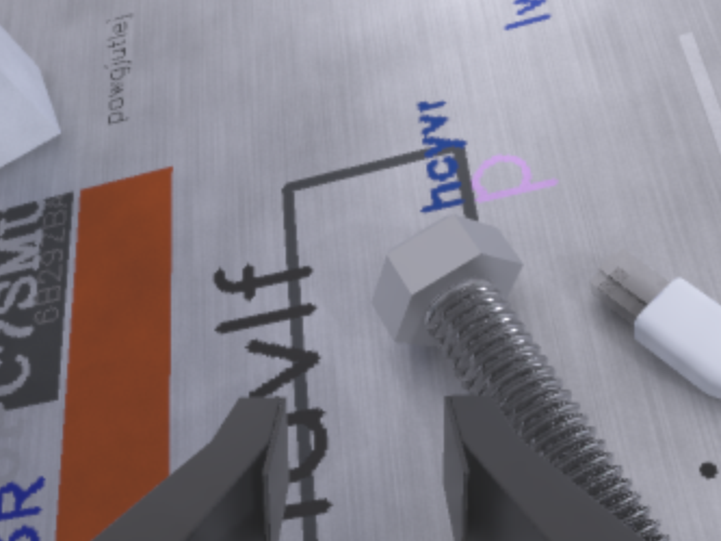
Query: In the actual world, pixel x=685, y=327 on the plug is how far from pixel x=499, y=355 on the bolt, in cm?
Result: about 4 cm
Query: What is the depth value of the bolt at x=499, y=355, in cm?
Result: about 19 cm
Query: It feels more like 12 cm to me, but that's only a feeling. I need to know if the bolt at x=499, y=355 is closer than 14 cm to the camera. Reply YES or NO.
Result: NO
